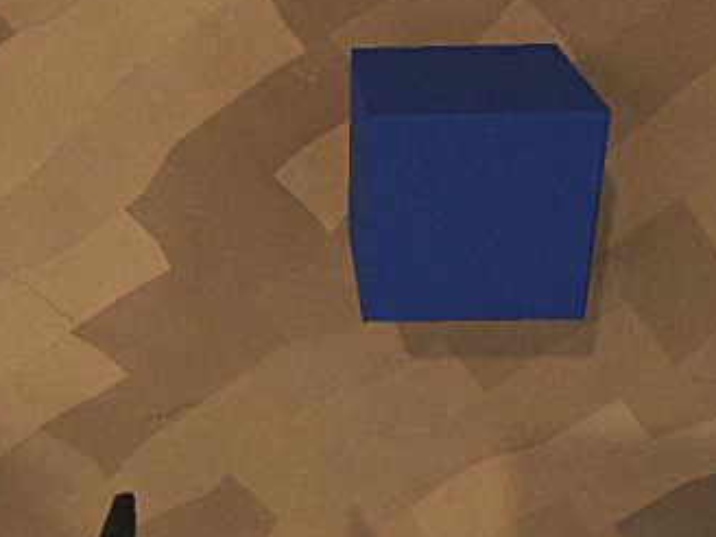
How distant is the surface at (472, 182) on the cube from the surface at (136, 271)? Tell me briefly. Straight line: 7.1 centimetres.
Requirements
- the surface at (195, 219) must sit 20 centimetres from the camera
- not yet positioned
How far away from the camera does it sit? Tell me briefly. Roughly 19.3 centimetres from the viewpoint.
